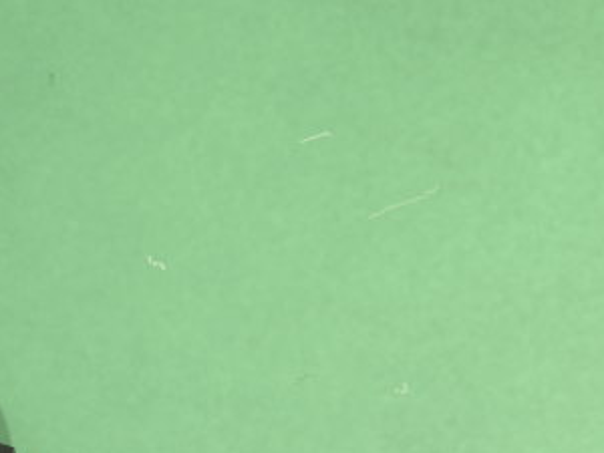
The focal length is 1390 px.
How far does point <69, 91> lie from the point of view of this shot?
0.214 m
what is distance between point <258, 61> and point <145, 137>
0.021 m
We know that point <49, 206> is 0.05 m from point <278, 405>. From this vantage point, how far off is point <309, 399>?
0.231 m
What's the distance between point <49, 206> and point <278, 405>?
0.05 m
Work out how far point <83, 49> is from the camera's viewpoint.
0.216 m
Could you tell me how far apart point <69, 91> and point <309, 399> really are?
0.064 m
